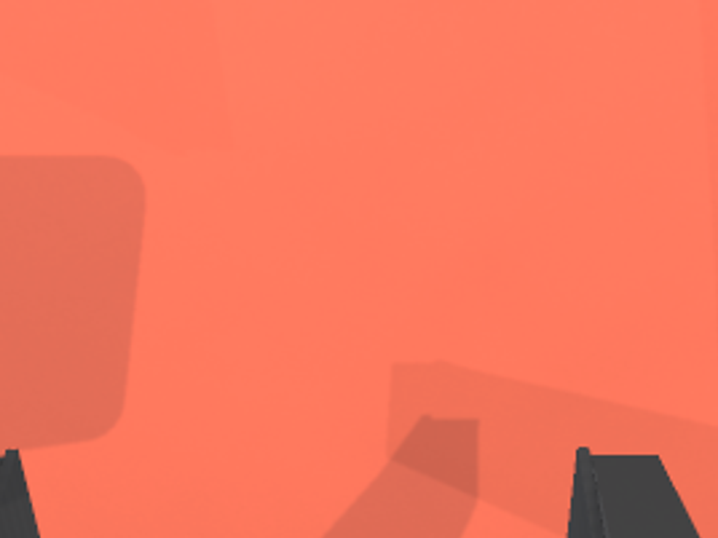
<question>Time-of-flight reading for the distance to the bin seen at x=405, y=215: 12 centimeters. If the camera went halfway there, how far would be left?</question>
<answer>6 centimeters</answer>
